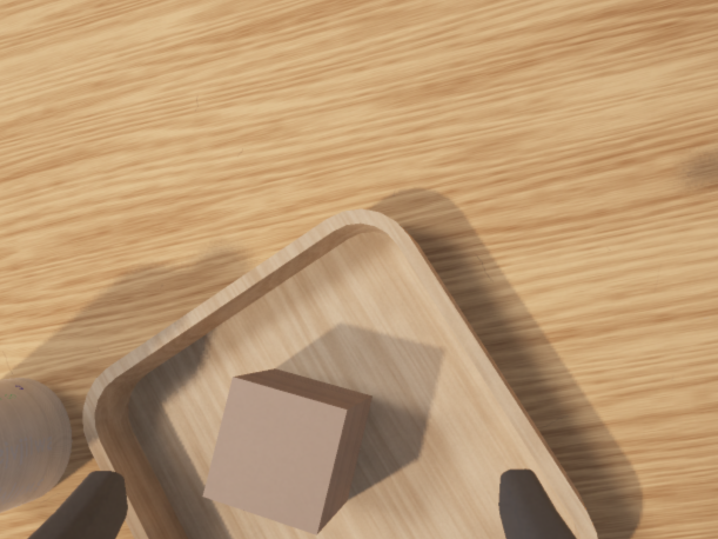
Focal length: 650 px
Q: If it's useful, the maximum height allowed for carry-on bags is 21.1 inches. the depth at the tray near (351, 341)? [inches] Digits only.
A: 11.8
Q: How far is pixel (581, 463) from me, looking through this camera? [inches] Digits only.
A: 10.8
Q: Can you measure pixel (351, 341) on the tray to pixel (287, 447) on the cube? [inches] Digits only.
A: 2.5
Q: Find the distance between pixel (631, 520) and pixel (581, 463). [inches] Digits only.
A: 1.2
